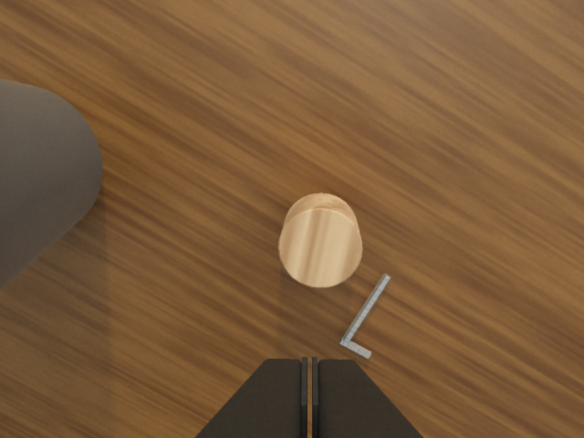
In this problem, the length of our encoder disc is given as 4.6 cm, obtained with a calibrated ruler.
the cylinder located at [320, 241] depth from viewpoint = 16.6 cm
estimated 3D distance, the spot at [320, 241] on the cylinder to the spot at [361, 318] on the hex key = 4.6 cm
